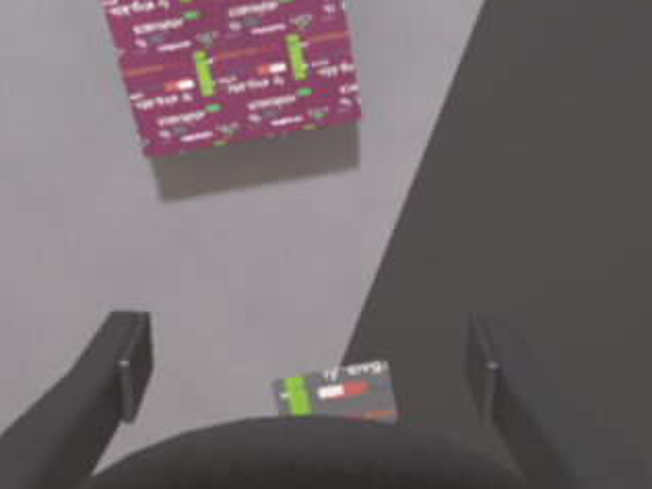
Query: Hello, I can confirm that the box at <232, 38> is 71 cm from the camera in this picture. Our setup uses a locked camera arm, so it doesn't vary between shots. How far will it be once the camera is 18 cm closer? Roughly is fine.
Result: 53 cm
